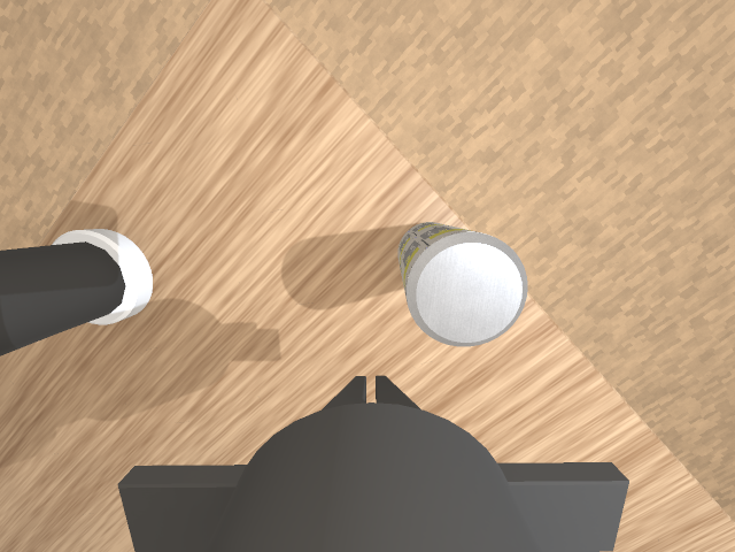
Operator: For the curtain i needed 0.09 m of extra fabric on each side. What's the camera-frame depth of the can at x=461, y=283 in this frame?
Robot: Approx. 0.124 m.
